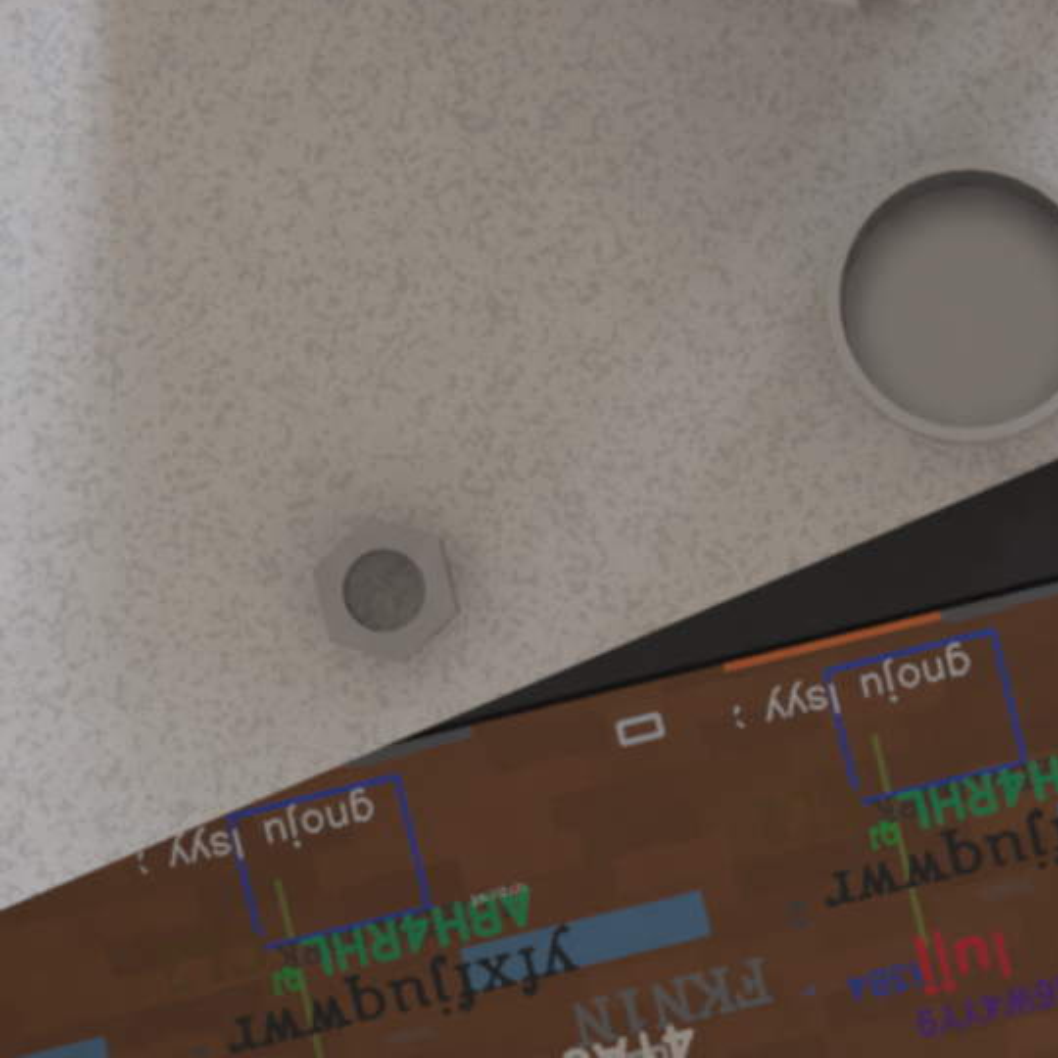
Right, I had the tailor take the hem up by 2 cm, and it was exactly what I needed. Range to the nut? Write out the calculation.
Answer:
Physical size ~ 3.6 cm
Opposite edges: (332, 641), (438, 539)
Size in pixels = sqrt((438 - 332)**2 + (641 - 539)**2) = 147 px
Focal length ~ 8430 px
Depth = focal length * physical size / size in pixels = 8430 * 3.6 / 147 = 206.4 cm
